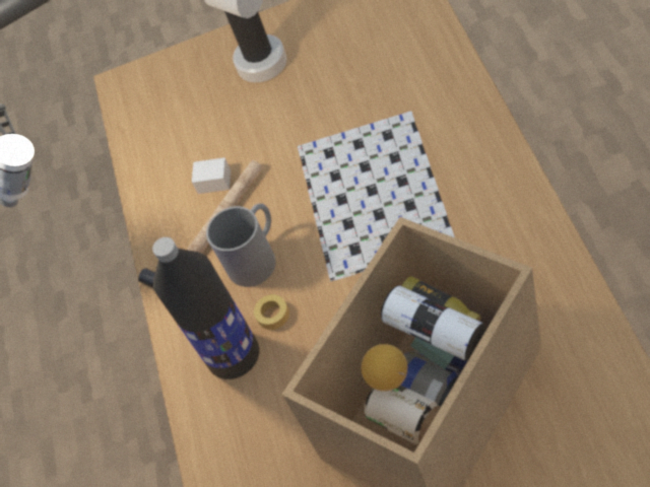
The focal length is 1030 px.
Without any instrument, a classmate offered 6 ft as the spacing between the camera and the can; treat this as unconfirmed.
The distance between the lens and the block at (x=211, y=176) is 6 ft.
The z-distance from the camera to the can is 4 ft.
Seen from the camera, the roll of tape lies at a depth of 5 ft.
